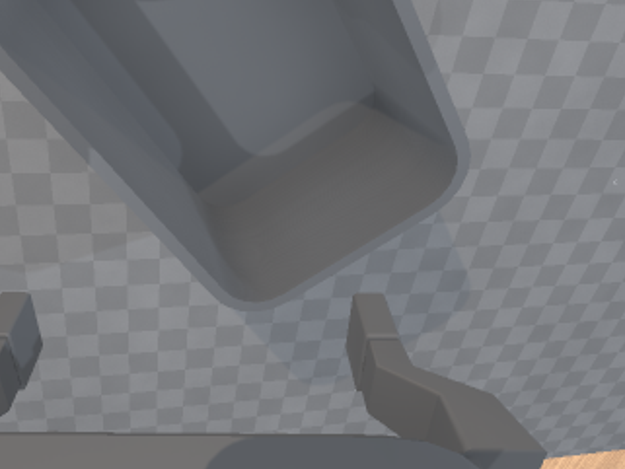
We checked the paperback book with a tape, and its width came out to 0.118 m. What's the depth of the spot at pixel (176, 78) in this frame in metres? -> 0.226
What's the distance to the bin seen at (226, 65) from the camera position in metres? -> 0.23
